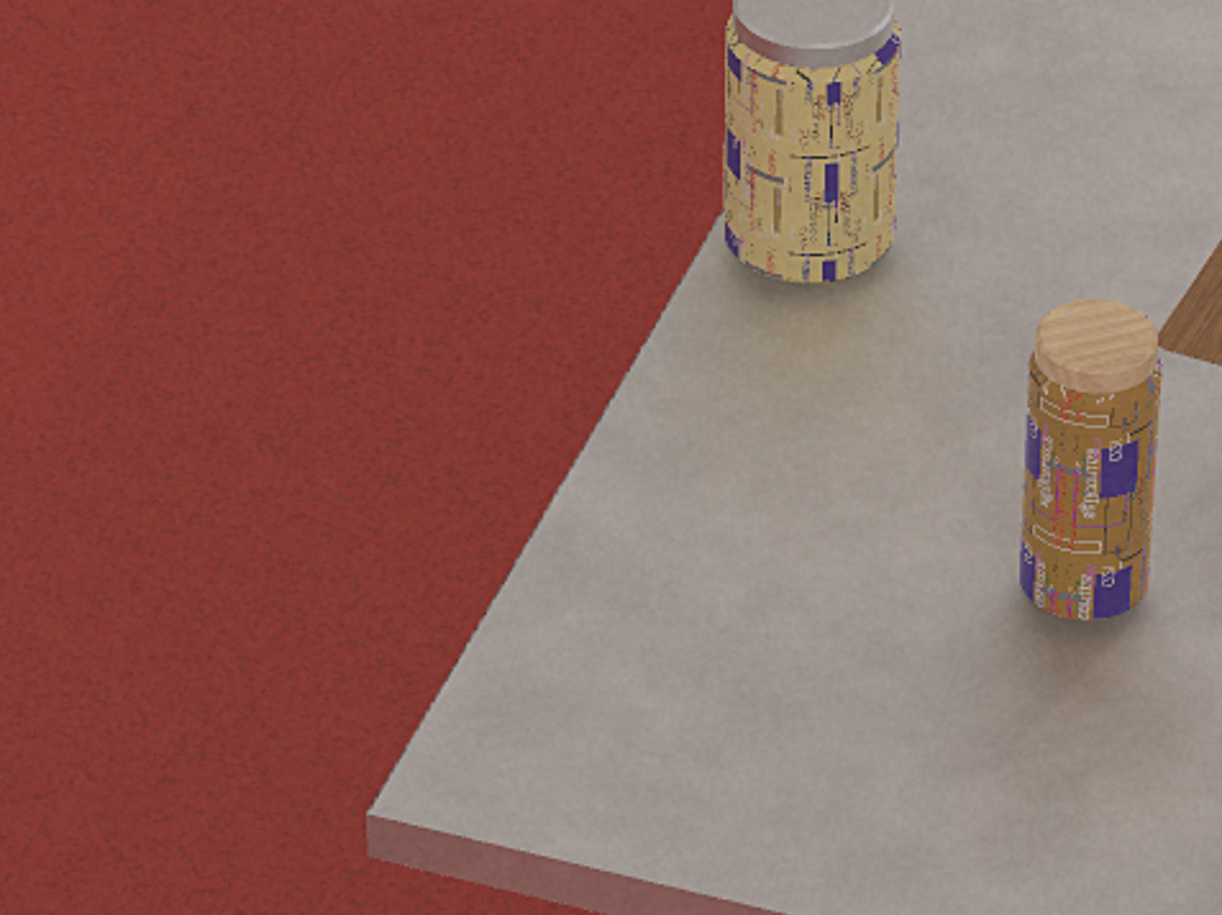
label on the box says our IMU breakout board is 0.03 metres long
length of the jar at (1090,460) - 0.15 metres
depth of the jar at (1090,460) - 3.05 metres
